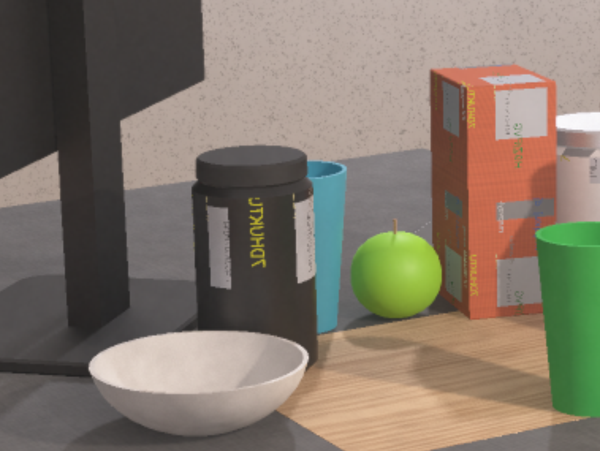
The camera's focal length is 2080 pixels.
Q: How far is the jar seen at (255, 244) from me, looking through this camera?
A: 1.31 meters
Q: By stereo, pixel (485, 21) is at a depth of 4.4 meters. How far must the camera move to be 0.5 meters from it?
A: 3.9 meters
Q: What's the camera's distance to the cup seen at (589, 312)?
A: 1.34 meters
